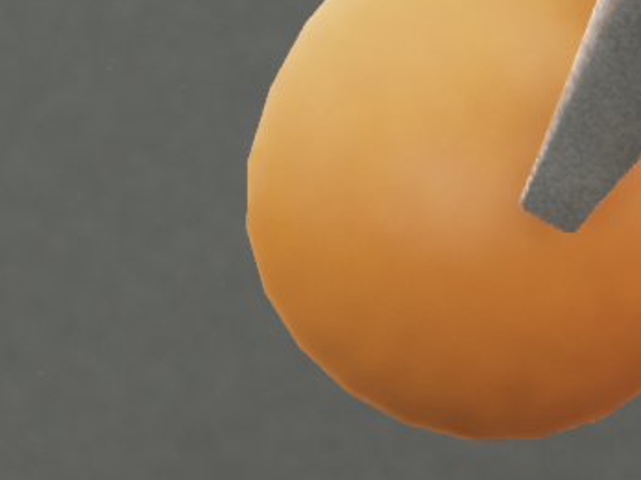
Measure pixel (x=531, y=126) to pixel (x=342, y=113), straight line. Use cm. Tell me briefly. It's about 2.8 centimeters.
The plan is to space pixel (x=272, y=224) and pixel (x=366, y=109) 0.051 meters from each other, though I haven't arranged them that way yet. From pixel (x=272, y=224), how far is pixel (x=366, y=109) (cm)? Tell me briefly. The distance is about 2.6 centimeters.
